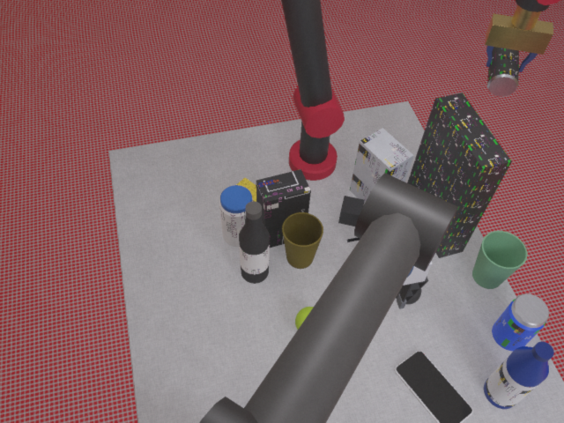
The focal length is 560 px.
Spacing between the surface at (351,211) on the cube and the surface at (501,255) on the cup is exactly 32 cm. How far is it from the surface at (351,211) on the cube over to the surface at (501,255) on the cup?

Straight line: 32 cm.

